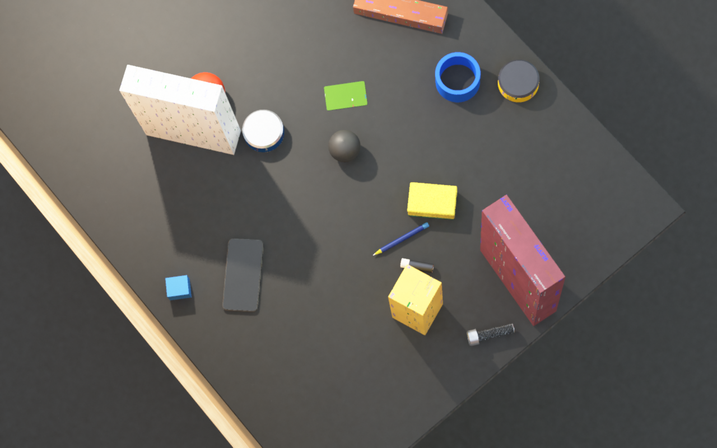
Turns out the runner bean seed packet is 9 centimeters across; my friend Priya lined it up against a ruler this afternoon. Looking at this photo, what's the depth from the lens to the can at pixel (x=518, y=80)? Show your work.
Real span ≈ 8.4 cm
Edge pixels: (498, 80), (539, 80)
Apparent span = 539 − 498 = 41 px
Focal length ≈ 1580 px
Depth = focal length × real span / apparent span = 1580 × 8.4 / 41 = 323.7 cm
